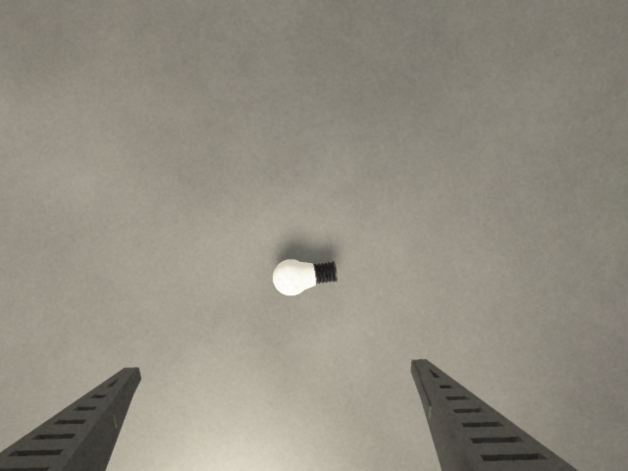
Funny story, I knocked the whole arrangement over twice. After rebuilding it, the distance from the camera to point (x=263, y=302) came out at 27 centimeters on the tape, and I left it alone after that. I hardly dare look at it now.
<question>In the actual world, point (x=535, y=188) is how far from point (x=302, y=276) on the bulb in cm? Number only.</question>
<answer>17.4</answer>
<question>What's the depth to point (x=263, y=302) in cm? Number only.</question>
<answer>27</answer>
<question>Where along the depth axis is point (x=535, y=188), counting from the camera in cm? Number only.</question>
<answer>29</answer>
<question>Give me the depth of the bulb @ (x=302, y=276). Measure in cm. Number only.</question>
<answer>25.3</answer>
